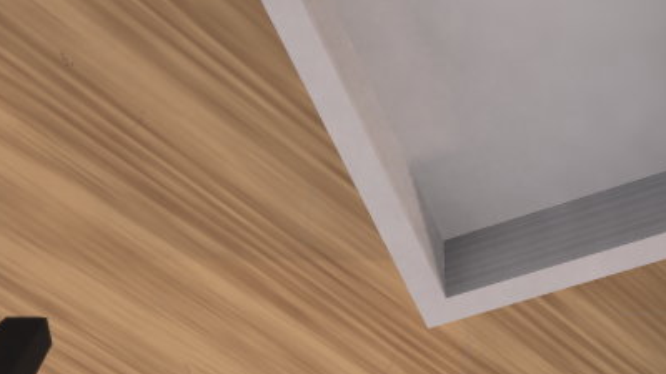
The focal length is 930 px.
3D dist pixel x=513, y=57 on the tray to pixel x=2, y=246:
118 mm
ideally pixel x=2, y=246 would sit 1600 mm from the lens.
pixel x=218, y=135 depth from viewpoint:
190 mm
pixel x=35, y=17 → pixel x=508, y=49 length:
89 mm
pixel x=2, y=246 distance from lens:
209 mm
